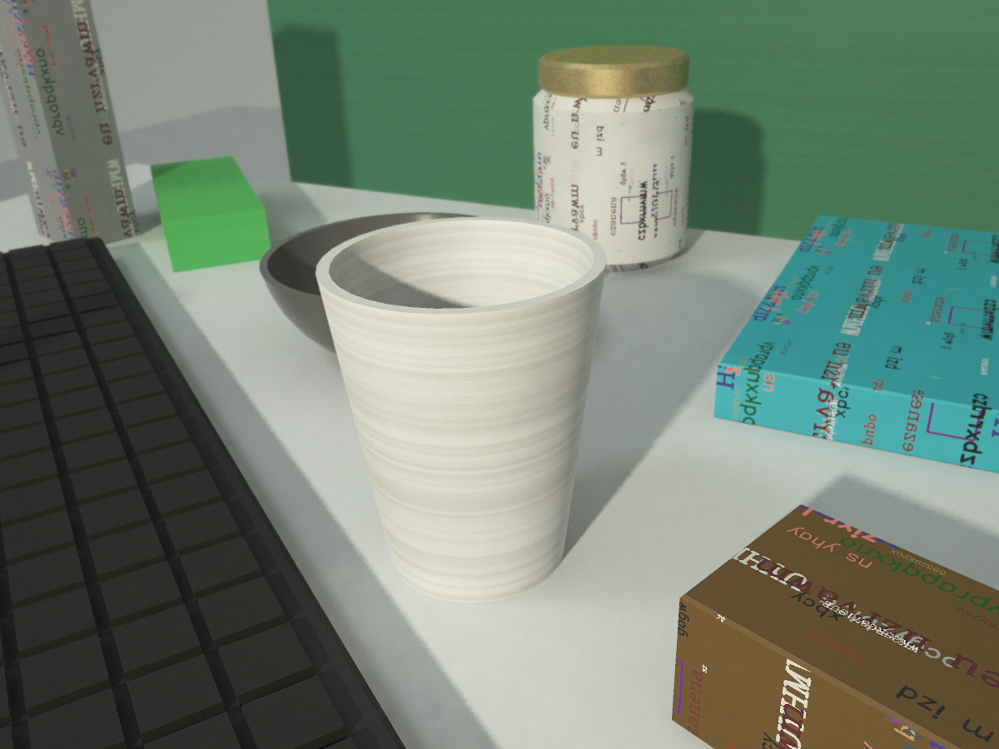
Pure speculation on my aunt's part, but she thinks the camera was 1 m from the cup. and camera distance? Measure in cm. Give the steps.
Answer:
Actual size ≈ 5.7 cm
Edges: (359, 435), (589, 375)
Apparent size = √((589 − 359)² + (435 − 375)²) = 238 px
Focal length ≈ 920 px
Distance from the camera = focal length × actual size / apparent size = 920 × 5.7 / 238 = 22.0 cm
